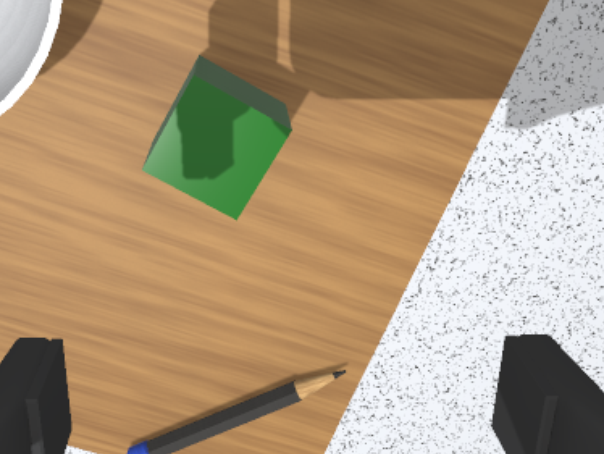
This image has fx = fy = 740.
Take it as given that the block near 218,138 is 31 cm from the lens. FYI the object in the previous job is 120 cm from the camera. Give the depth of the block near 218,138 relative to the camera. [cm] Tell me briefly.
You said it's 31 cm.
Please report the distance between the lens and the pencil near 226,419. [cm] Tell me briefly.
40.8 cm.
